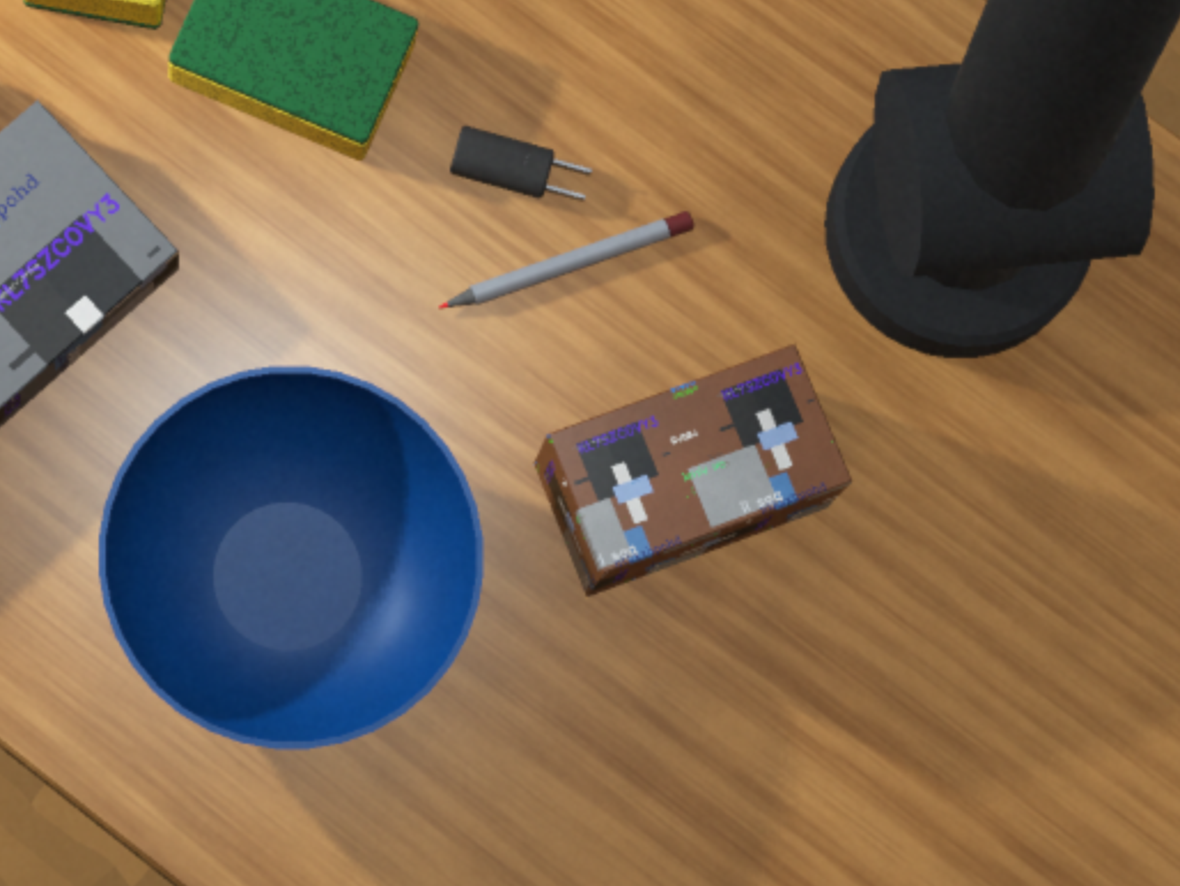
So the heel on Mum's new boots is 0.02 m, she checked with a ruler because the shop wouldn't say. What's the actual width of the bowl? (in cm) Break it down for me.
Distance ~ 163.8 cm
Opposite edges: (99, 556), (483, 556)
Apparent span = 483 - 99 = 384 px
Focal length ~ 3750 px
Physical span = distance * apparent span / focal length = 163.8 * 384 / 3750 = 16.8 cm
